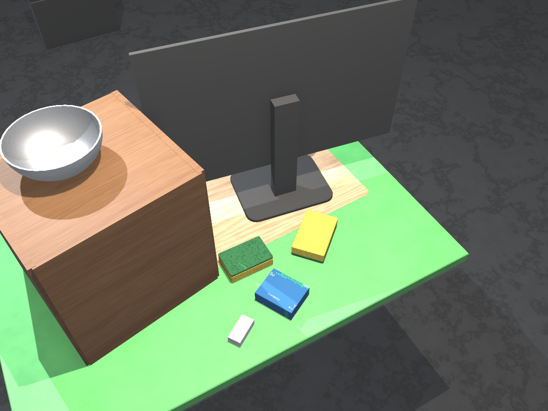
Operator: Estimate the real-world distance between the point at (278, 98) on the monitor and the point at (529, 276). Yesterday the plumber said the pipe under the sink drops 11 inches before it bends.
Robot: The distance is about 63.8 inches.
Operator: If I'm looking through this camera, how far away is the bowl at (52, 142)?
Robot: The bowl at (52, 142) sits about 36.6 inches away.
